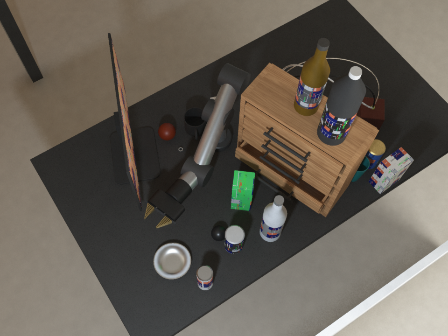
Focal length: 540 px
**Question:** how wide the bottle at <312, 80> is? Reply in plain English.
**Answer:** I'd say 0.2 ft.

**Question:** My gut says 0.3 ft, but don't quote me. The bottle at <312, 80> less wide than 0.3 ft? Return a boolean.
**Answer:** True

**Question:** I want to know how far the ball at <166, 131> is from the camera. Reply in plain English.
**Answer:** Approximately 6.6 ft.

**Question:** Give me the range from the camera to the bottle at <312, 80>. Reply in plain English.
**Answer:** Maybe 4.8 ft.

